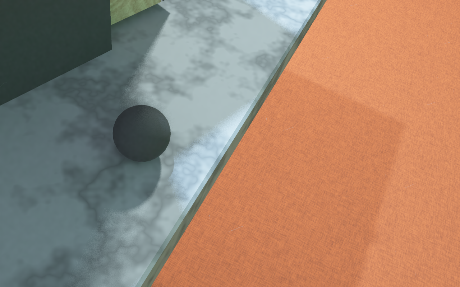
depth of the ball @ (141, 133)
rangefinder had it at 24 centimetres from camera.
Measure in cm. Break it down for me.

Depth ~ 24.0 cm, as given
So the depth is 24.0 cm.
